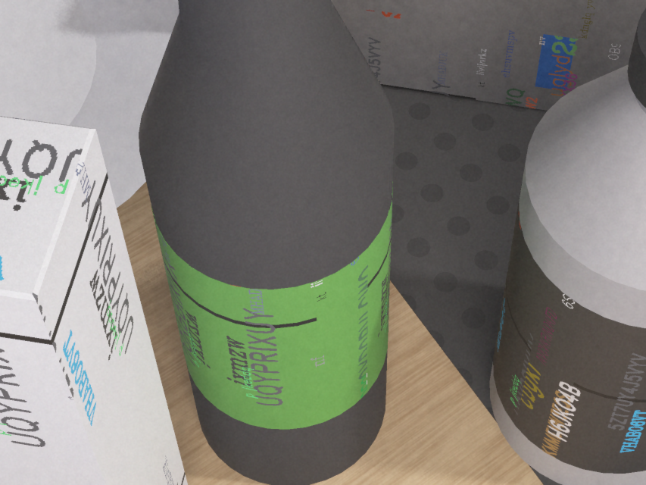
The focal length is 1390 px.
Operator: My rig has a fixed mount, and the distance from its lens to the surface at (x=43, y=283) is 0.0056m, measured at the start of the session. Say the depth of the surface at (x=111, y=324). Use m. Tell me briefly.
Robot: I'd say 0.299m.
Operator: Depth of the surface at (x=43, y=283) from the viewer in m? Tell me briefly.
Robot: About 0.249m, going by the photo. Is 0.0056m a typo?
